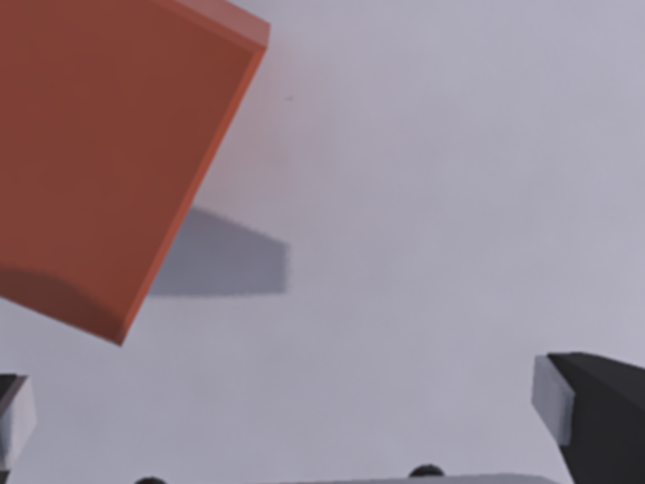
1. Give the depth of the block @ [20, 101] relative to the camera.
~9.4 cm
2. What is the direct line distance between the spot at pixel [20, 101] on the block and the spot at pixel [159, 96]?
~1.9 cm
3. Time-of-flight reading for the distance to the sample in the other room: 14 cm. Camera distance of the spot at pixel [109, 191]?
~9.9 cm
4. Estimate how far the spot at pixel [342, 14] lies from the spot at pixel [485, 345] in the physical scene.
~8.6 cm
